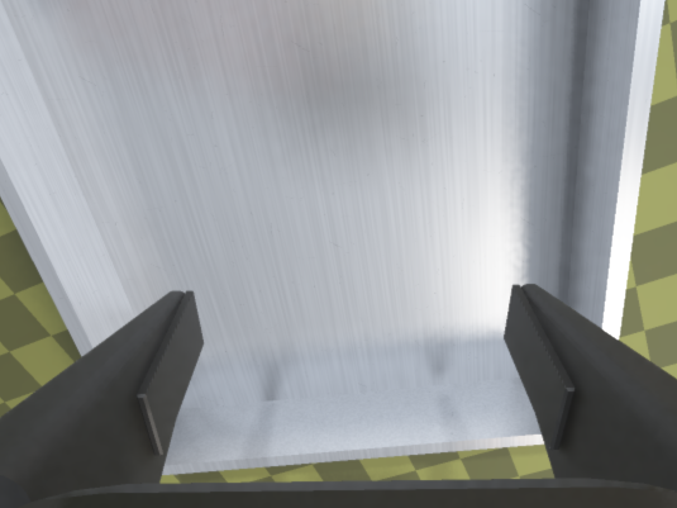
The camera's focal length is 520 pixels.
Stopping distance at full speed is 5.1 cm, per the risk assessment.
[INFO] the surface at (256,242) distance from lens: 18.6 cm.
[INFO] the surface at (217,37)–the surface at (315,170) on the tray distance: 4.9 cm.
